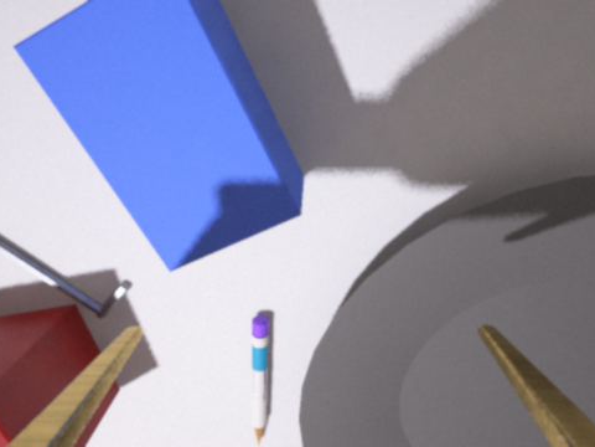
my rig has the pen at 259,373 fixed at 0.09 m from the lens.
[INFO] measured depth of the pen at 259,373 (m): 0.09
